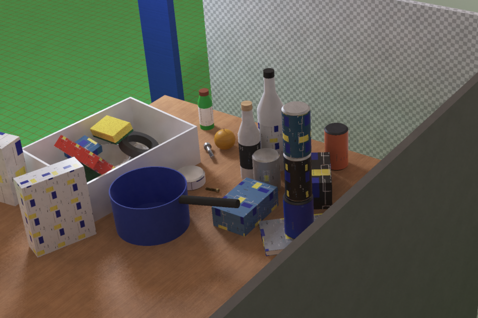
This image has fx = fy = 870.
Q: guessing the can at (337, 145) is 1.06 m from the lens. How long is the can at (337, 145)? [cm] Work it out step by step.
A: Depth ~ 243.2 cm
Edges: (336, 122), (336, 170)
Size in the image = 170 - 122 = 48 px
True size = depth * size in the image / focal length = 243.2 * 48 / 870 = 13.4 cm
